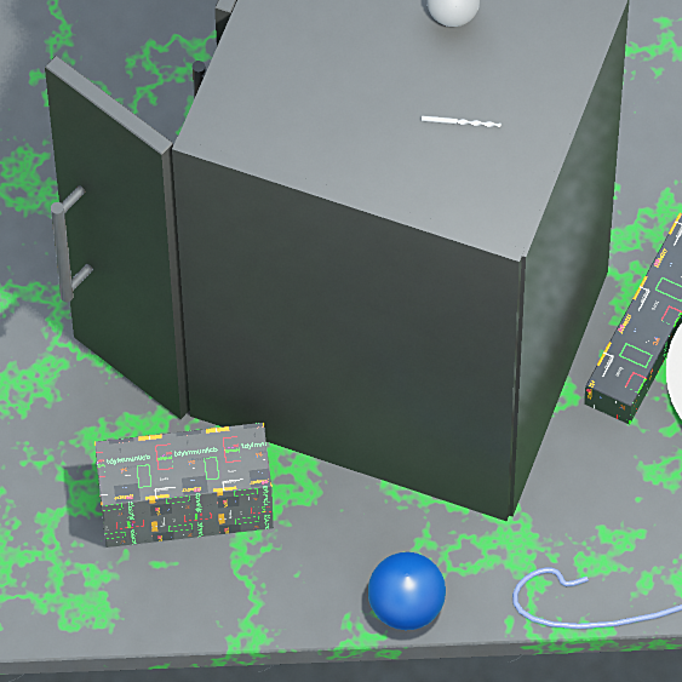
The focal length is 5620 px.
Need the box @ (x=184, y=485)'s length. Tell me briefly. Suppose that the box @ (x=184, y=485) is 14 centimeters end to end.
It's 14 centimeters, as stated.
